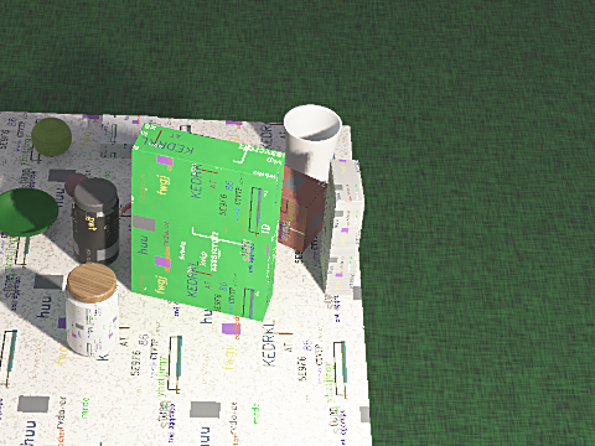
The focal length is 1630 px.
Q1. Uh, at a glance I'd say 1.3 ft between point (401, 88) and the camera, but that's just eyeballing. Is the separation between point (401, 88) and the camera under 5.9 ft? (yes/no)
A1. no

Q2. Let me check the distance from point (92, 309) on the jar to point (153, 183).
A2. approx 0.6 ft

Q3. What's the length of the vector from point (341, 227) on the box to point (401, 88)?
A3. Around 6.2 ft, point to point.

